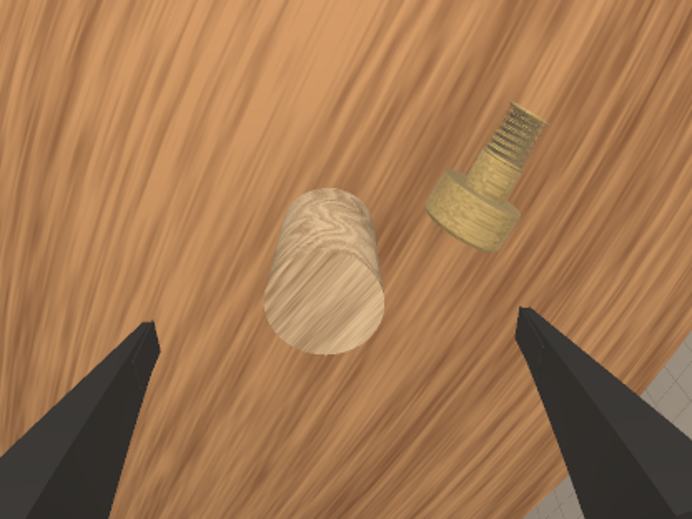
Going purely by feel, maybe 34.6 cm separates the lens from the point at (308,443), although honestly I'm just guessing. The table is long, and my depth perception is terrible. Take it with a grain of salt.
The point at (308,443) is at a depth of 25.1 cm.
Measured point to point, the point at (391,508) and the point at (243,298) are 14.9 cm apart.
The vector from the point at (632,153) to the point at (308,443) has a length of 19.2 cm.
